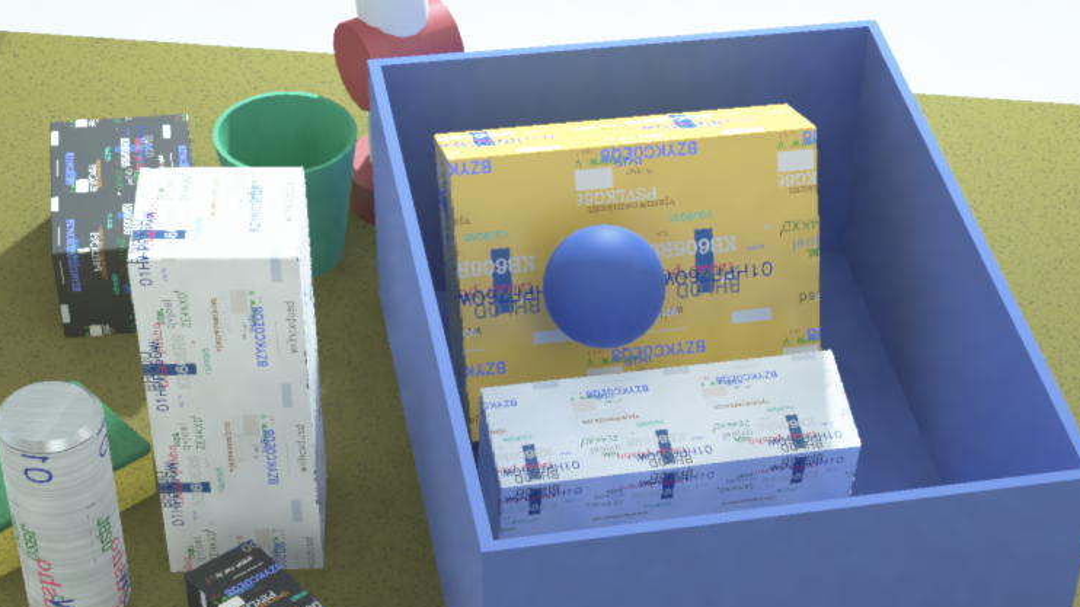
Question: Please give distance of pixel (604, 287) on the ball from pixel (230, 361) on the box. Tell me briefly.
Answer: Close to 0.7 feet.

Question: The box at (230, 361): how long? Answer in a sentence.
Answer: It's about 0.7 feet long.

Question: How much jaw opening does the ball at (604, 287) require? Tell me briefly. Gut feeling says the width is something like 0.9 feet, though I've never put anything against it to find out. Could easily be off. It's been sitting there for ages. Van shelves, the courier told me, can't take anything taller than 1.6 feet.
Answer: 0.2 feet wide.

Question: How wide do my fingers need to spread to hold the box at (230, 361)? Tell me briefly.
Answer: Something like 0.3 feet.

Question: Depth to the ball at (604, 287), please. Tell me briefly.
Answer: 4.3 feet, roughly.

